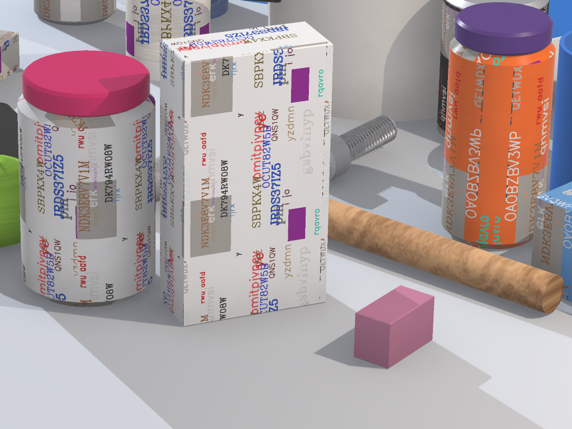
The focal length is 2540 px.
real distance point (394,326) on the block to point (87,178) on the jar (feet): 0.7
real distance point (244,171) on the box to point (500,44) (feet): 0.6
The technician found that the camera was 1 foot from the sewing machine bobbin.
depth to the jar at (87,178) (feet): 5
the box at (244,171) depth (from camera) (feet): 4.9
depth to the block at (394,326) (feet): 4.9
